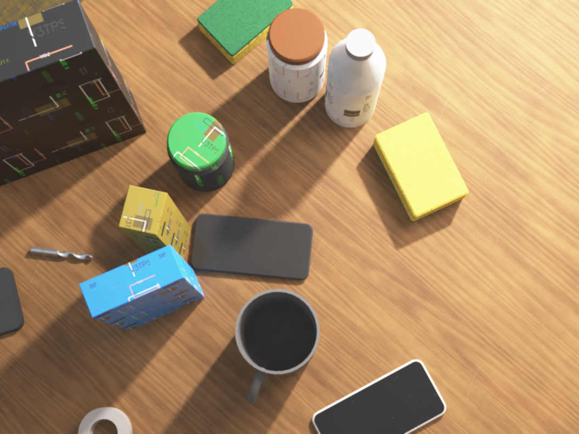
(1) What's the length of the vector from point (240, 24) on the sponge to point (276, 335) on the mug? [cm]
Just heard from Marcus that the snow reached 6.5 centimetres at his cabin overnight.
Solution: Roughly 37.8 centimetres.
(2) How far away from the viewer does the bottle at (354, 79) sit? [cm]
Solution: Roughly 93 centimetres.
